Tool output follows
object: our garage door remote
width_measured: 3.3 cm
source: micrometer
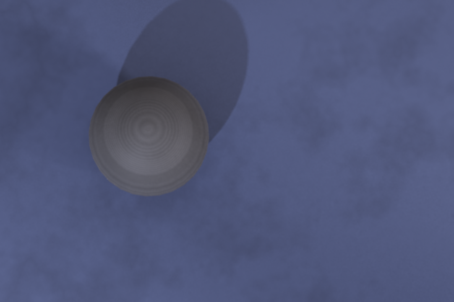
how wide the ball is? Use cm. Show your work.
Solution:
Distance from the camera ≈ 48.3 cm
Edges: (93, 114), (204, 158)
Size in pixels = √((204 - 93)² + (158 - 114)²) = 119 px
Focal length ≈ 1090 px
Actual size = distance from the camera × size in pixels / focal length = 48.3 × 119 / 1090 = 5.3 cm
